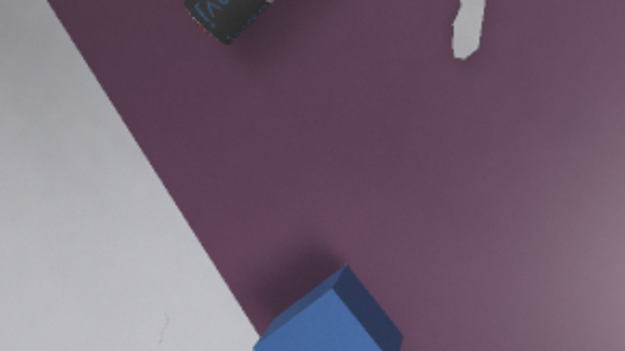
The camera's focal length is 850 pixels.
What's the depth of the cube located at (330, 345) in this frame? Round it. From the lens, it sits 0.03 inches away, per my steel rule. Roughly 8 inches. The 0.03 inches figure must have the wrong number or unit.
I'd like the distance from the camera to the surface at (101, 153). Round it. 9 inches
